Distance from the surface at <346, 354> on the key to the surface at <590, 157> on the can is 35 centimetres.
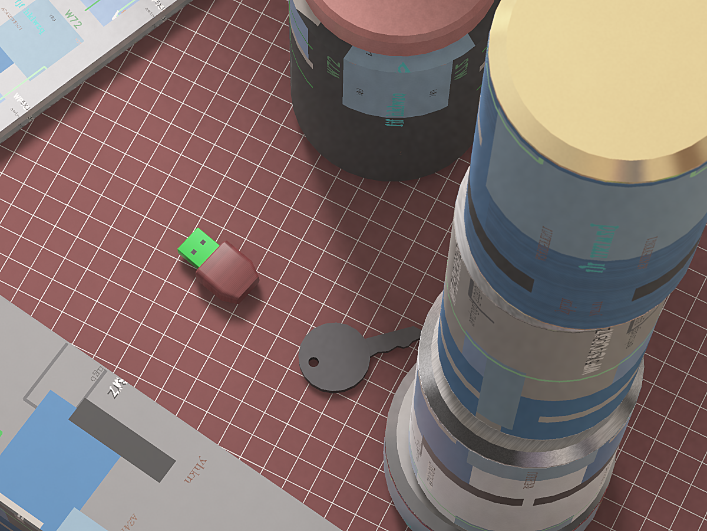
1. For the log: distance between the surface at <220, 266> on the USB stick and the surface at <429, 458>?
approx. 12.8 centimetres
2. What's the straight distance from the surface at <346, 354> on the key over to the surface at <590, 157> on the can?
35 centimetres
